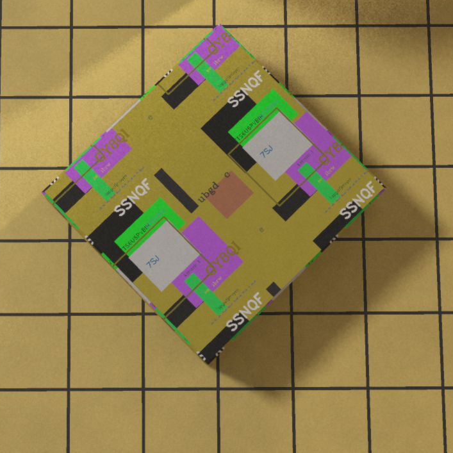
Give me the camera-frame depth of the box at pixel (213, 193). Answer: The box at pixel (213, 193) has a depth from the camera of 41.4 cm.
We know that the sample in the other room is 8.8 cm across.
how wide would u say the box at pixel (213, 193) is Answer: For the box at pixel (213, 193), the width is 8.5 cm.
